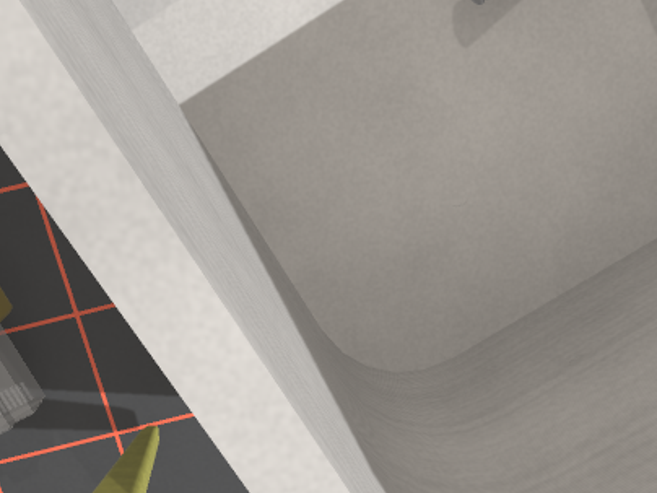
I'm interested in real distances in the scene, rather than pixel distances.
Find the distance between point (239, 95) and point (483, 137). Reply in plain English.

They're about 4 centimetres apart.

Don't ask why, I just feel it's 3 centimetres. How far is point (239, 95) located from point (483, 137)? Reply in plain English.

That's roughly 4 centimetres.

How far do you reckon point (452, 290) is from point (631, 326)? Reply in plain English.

2.8 centimetres or so.

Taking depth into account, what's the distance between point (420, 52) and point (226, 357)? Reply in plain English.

Looks like 7.4 centimetres.

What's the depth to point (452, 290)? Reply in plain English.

The camera is 11.8 centimetres from point (452, 290).

